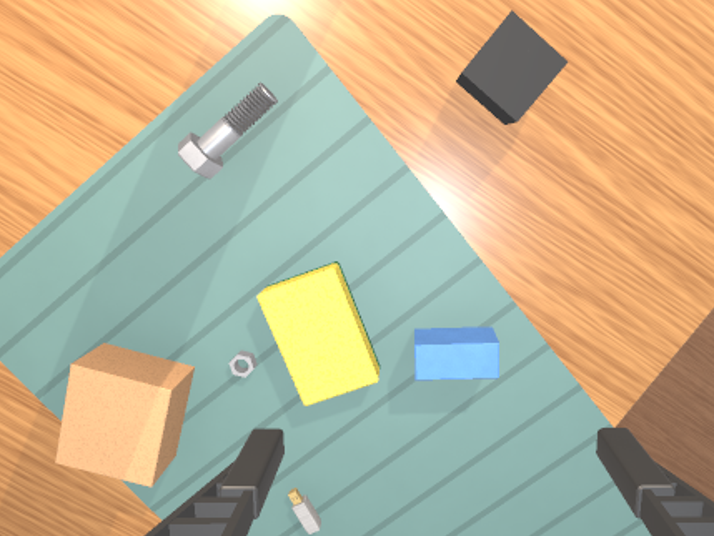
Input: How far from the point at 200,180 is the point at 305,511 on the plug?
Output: roughly 12.2 inches
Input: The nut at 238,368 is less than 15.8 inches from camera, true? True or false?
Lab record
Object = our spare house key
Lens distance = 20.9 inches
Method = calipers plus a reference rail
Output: false
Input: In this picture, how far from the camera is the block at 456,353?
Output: roughly 16.2 inches
